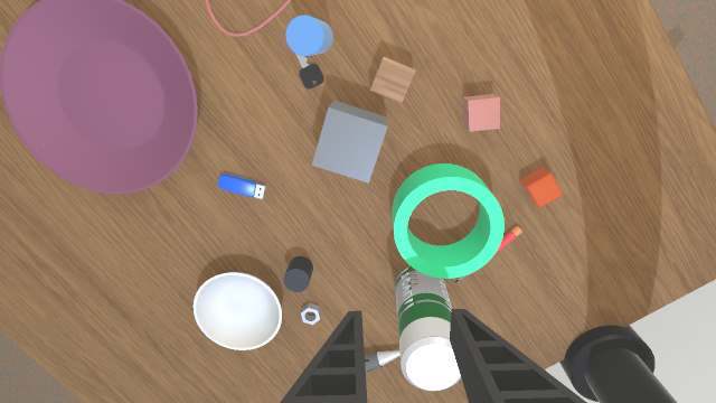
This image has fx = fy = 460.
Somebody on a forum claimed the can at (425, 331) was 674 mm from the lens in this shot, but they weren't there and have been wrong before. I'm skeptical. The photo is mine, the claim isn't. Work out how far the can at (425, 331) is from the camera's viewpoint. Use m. 0.372 m
